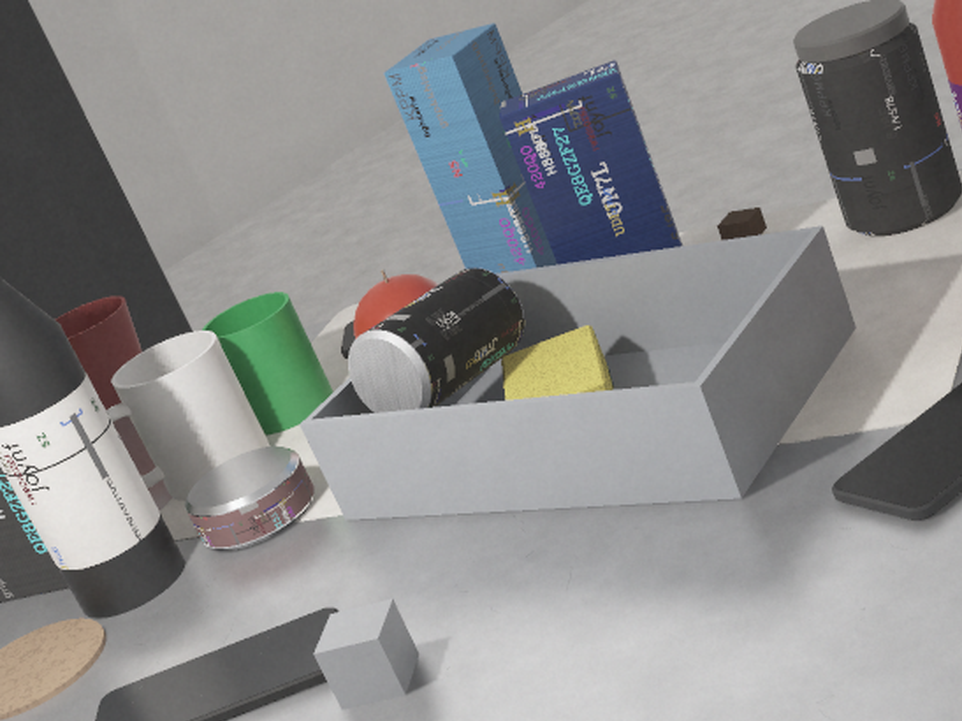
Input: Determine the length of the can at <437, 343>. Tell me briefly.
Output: Estimated 0.13 meters.
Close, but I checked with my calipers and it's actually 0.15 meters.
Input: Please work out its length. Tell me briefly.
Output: The stated value is 0.15 meters.
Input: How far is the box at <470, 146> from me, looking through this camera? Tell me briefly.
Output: That's 1.514 meters.
